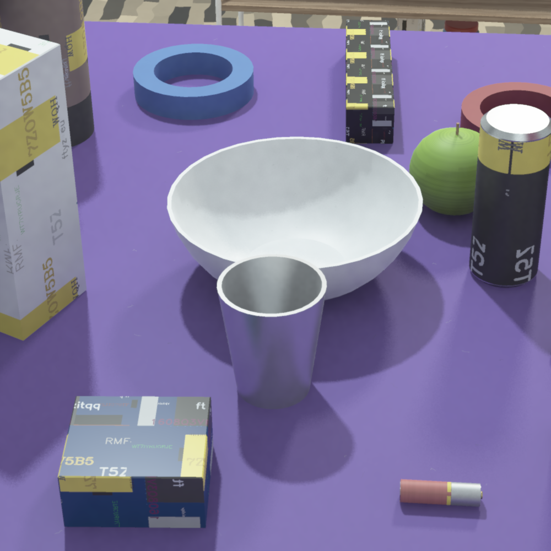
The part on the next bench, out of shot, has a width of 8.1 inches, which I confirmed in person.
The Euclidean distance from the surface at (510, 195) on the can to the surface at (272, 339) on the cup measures 9 inches.
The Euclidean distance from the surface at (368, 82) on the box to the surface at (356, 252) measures 9.4 inches.
